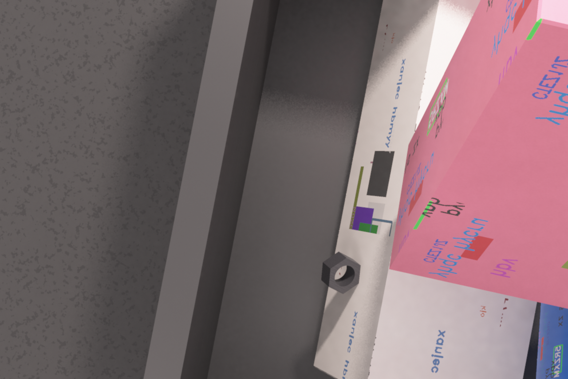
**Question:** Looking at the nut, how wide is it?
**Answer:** Approximately 2 cm.

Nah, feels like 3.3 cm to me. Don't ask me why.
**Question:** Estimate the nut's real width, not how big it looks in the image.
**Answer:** Approximately 2 cm.

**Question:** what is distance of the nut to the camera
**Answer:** Approximately 55.3 cm.

